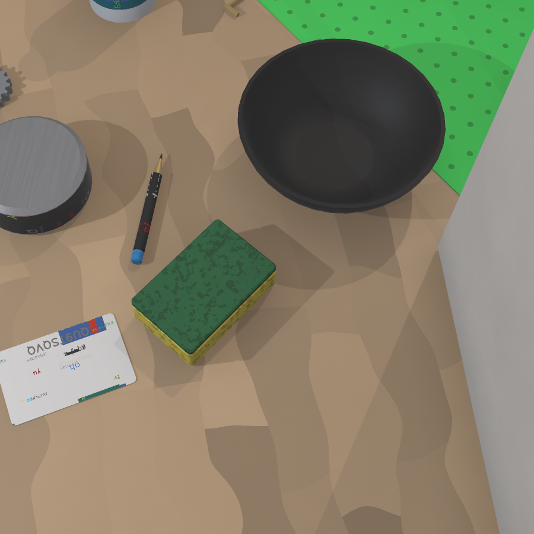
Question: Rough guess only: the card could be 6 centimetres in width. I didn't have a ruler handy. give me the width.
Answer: approximately 5.3 centimetres

